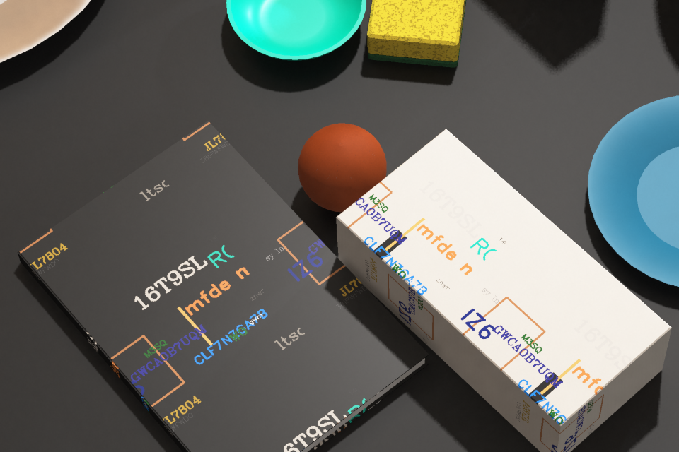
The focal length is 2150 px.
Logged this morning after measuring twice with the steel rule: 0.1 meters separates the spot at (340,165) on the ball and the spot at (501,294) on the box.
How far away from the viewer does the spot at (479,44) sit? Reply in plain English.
The range from the camera to the spot at (479,44) is 1.07 meters.
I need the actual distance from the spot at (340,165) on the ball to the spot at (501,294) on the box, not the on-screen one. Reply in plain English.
Between the spot at (340,165) on the ball and the spot at (501,294) on the box, the distance is 0.1 meters.
